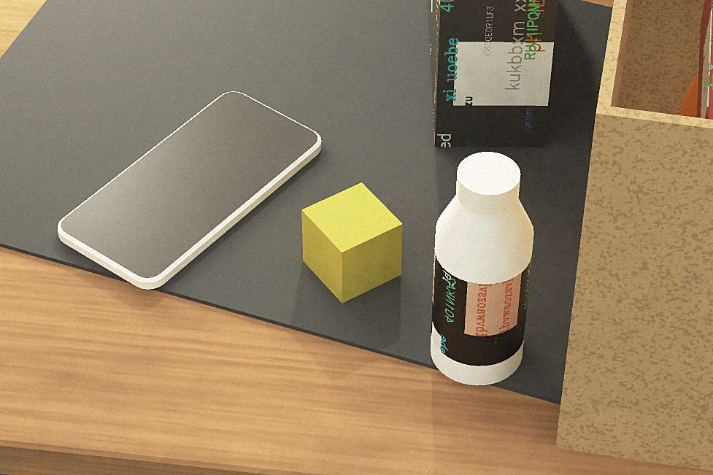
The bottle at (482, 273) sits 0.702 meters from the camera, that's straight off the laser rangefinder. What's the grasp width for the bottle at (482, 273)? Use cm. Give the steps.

Distance from the camera = 70.2 cm (from the question)
Edge pixels: (434, 264), (530, 272)
Span in the image = √((530 - 434)² + (272 - 264)²) = 96 px
Focal length ≈ 1920 px
Real span = distance from the camera · span in the image / focal length = 70.2 · 96 / 1920 = 3.5 cm
